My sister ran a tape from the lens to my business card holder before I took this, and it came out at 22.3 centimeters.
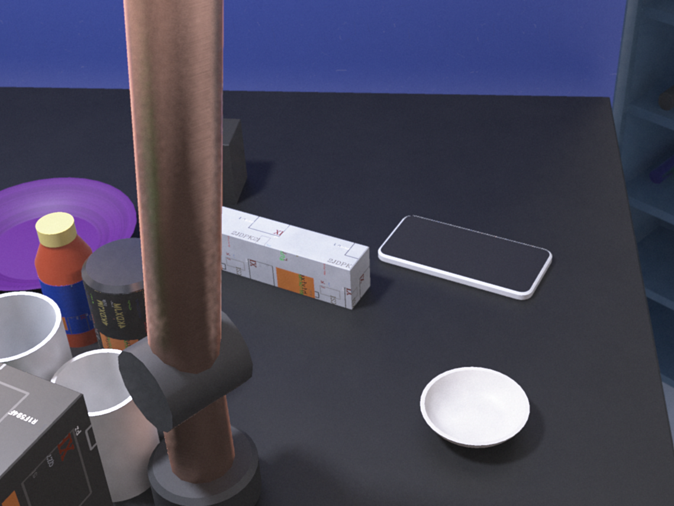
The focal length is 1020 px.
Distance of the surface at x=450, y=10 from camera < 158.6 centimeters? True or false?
true
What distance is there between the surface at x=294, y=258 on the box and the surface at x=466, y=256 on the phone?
15.9 centimeters
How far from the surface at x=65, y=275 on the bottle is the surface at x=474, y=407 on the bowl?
34.1 centimeters
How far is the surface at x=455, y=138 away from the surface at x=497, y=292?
26.7 centimeters
